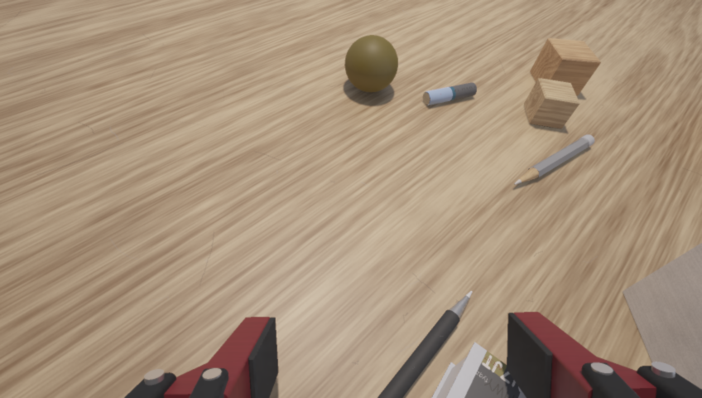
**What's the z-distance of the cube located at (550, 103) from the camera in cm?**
25.8 centimeters.

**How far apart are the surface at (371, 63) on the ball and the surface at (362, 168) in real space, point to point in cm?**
7.8 centimeters.

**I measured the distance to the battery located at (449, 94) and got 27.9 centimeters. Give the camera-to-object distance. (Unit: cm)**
27.9 centimeters.

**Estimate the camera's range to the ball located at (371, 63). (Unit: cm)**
25.4 centimeters.

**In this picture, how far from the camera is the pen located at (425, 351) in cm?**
15.8 centimeters.

